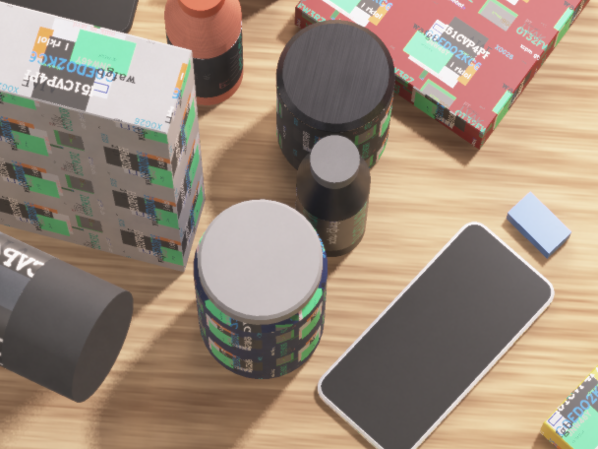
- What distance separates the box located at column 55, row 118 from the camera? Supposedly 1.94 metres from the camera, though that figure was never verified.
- About 1.48 metres.
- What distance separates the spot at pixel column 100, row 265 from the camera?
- It's 1.72 metres away.
